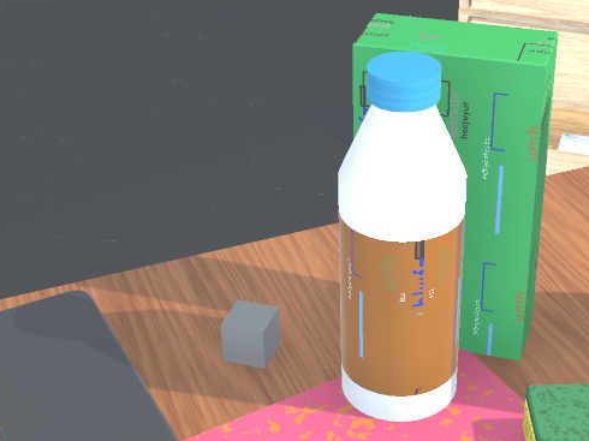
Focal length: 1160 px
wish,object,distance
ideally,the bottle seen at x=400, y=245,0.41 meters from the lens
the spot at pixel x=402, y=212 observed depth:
0.467 meters
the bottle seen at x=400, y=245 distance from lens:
0.475 meters
